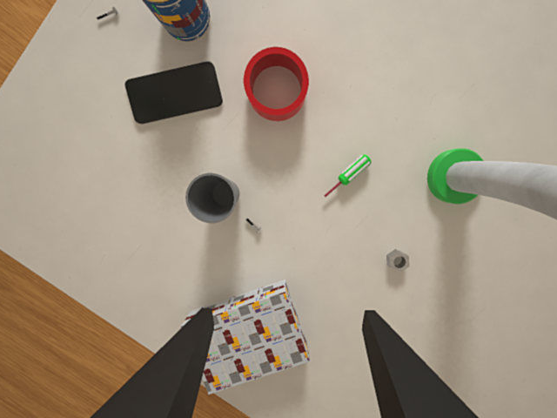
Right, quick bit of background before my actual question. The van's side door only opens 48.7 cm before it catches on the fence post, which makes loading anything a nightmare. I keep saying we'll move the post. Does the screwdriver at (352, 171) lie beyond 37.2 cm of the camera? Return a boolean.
true
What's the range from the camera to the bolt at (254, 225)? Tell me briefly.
47.6 cm or so.
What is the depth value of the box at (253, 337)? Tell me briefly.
Looks like 45.2 cm.
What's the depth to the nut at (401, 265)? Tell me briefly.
Around 47.8 cm.
